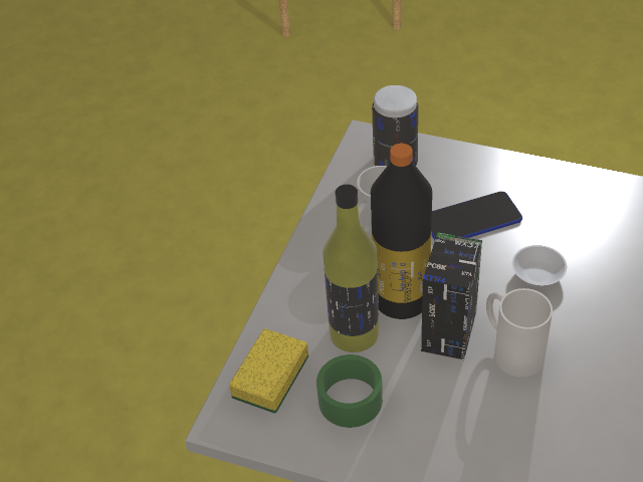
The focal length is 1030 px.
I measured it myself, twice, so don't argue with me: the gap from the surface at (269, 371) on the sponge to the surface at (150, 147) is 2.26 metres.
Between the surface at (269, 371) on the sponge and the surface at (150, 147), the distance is 2.26 metres.
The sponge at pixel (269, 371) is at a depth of 1.88 metres.
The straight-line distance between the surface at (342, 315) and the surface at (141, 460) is 1.38 metres.
